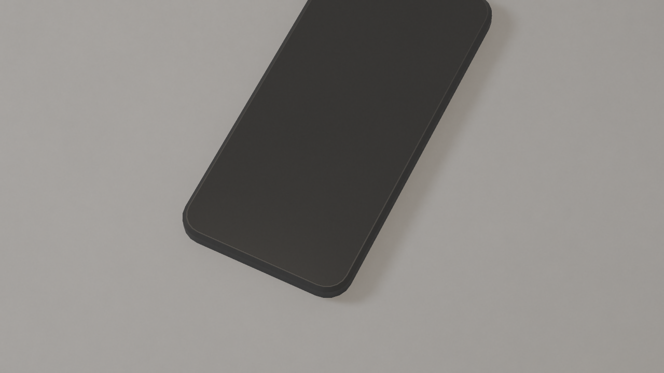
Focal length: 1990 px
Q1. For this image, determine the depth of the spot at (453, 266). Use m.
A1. Approximately 0.754 m

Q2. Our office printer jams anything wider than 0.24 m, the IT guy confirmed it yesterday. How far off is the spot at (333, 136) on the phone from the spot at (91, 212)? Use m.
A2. Approximately 0.098 m

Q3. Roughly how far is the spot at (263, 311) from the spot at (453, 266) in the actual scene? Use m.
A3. Approximately 0.074 m

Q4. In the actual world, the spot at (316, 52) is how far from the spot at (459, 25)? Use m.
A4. Approximately 0.059 m

